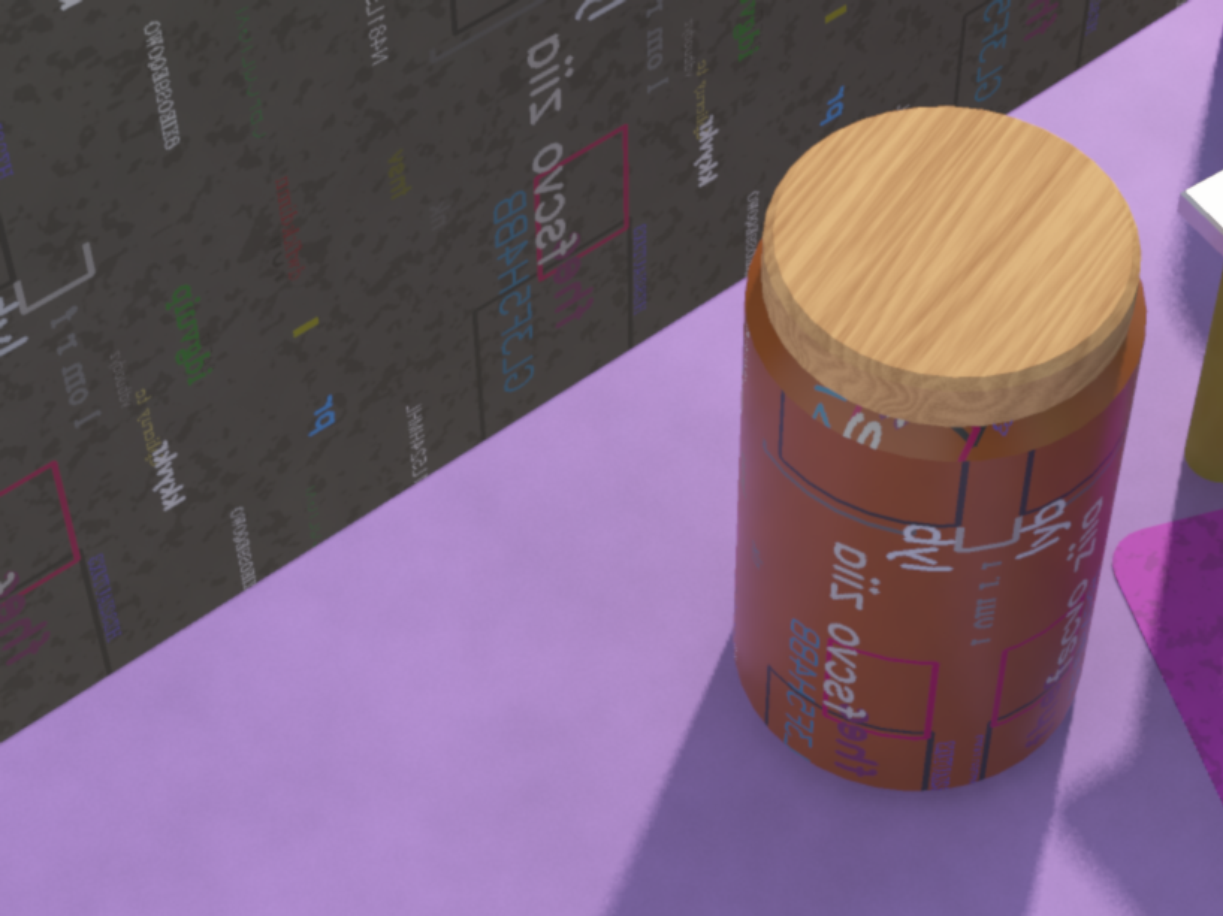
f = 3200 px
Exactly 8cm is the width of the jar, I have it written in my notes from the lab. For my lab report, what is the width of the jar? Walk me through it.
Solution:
Actual span = 8.0 cm, as given
There's nothing to calculate: the width is 8.0 cm.
